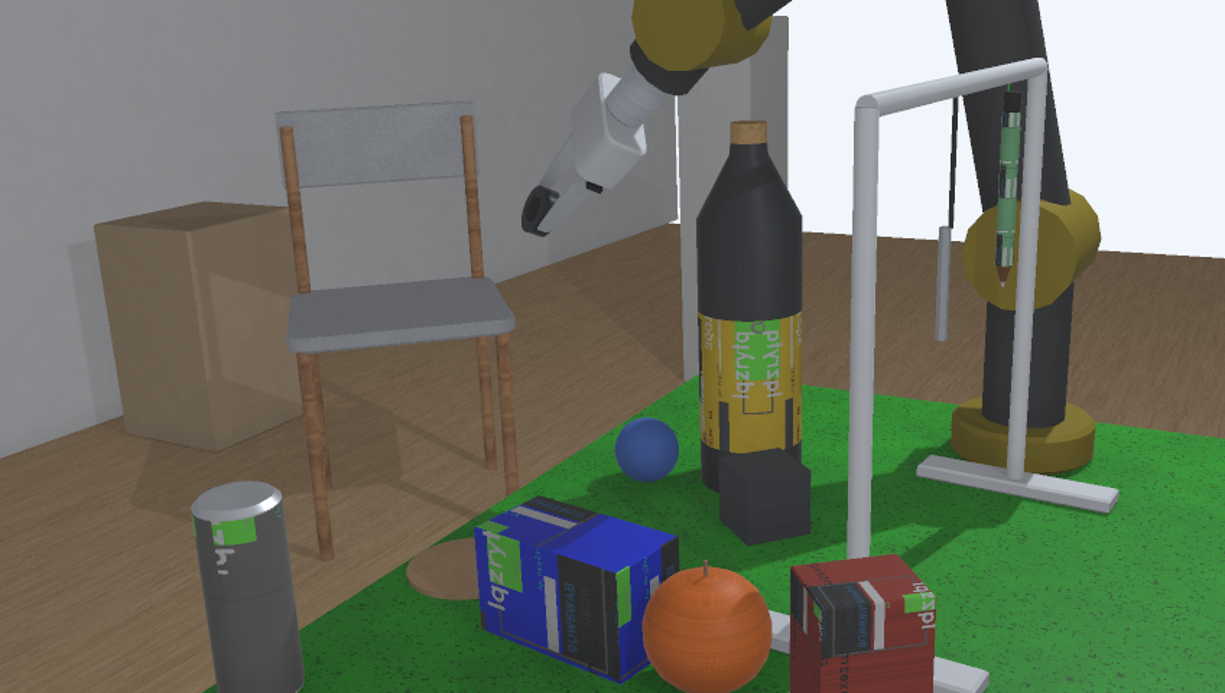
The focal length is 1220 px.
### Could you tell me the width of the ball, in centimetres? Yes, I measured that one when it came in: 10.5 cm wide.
10.5

